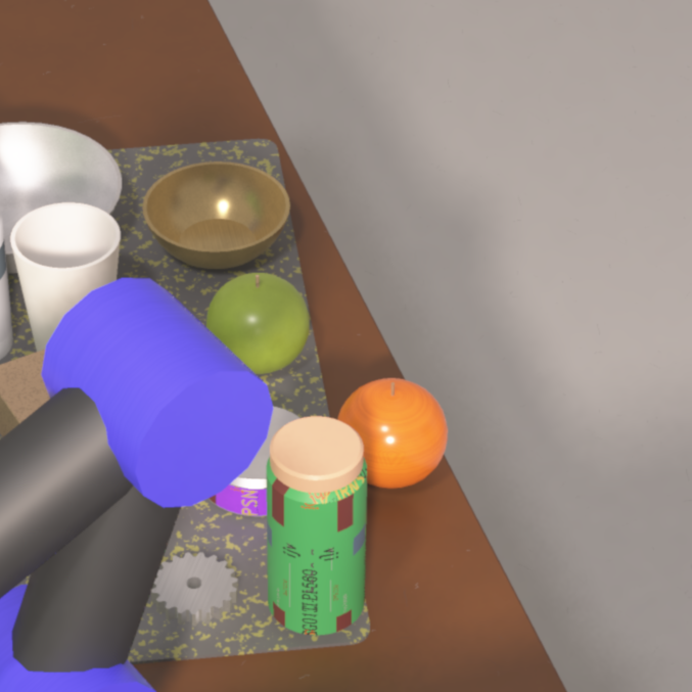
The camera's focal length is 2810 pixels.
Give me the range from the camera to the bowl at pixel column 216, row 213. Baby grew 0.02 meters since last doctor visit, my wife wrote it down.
2.19 meters
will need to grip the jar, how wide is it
0.06 meters
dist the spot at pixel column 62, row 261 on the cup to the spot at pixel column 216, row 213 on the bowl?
0.17 meters
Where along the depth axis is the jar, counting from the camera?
1.79 meters
